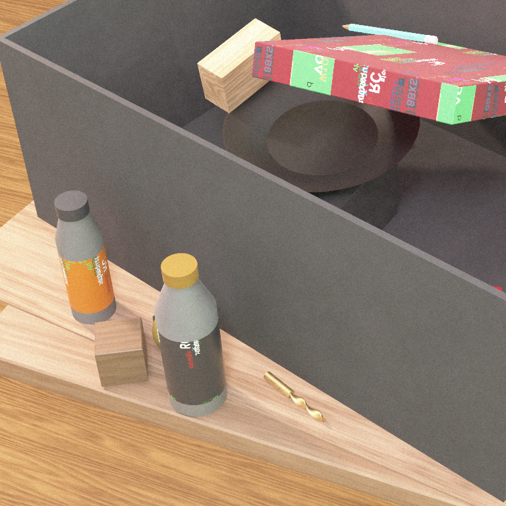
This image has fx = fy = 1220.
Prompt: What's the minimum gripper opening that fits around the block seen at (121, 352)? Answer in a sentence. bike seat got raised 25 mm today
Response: The block seen at (121, 352) measures 46 mm across.

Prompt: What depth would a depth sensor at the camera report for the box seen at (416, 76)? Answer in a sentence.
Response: Measured from the camera, the box seen at (416, 76) is 1031 mm away.

